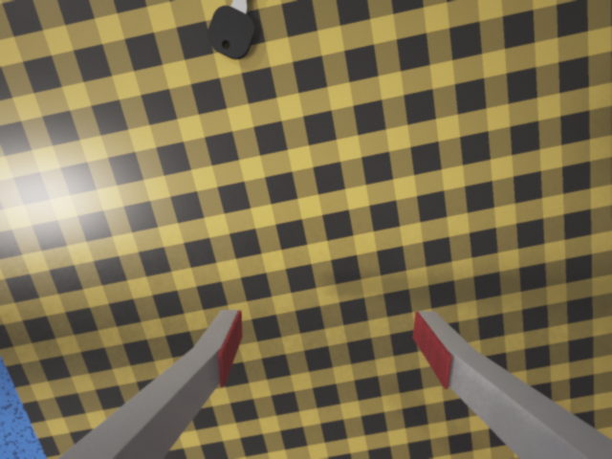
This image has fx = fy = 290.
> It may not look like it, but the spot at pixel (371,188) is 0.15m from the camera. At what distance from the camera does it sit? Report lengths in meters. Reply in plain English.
It's 0.15m, as stated.
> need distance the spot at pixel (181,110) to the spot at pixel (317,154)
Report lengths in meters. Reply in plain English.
It comes to 0.07m.
